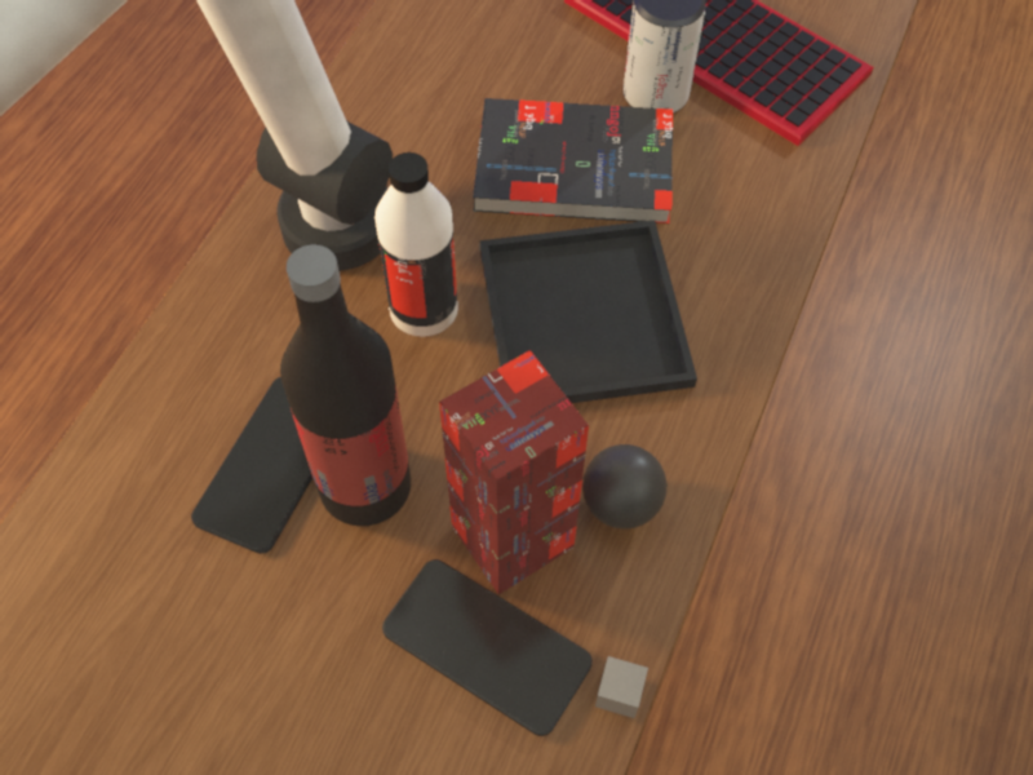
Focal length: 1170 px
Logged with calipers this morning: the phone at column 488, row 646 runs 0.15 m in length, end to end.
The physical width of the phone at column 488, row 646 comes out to 0.073 m.
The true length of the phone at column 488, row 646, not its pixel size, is 0.15 m.
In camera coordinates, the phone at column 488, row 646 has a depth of 0.878 m.
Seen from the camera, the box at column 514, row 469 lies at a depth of 0.735 m.
